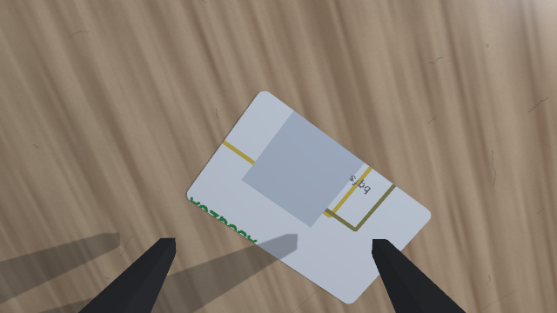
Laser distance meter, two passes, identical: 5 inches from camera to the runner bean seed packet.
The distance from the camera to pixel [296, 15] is 6 inches.
